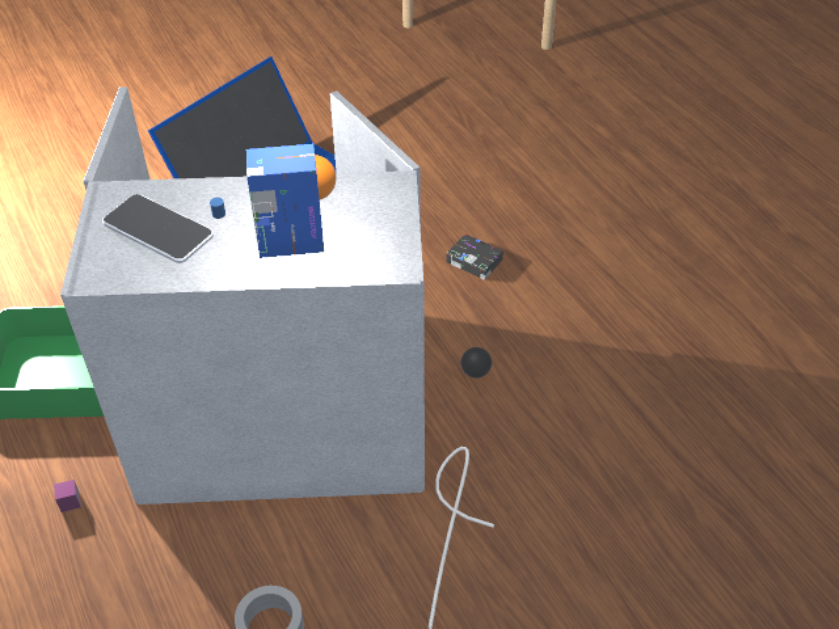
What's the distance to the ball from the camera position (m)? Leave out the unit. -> 2.05
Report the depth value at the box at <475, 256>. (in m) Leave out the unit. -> 2.28
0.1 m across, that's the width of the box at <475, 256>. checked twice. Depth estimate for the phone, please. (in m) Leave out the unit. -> 1.57
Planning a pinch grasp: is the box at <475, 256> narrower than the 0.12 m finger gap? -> yes
